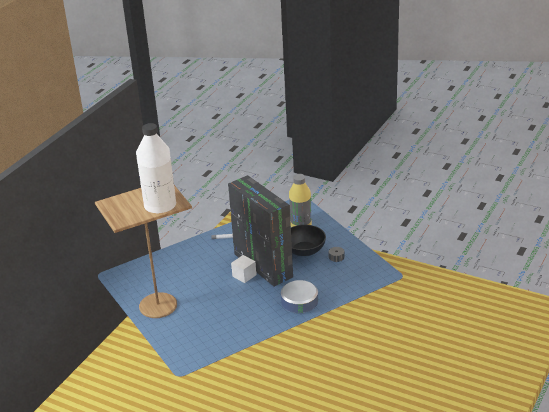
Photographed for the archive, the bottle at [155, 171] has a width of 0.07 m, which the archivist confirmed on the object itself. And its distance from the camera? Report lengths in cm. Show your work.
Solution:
Physical span = 7.0 cm (from the question)
Edge pixels: (138, 170), (171, 165)
Span in the image = sqrt((171 - 138)**2 + (170 - 165)**2) = 33 px
Focal length ~ 990 px
Distance = focal length * physical span / span in the image = 990 * 7.0 / 33 = 210.0 cm
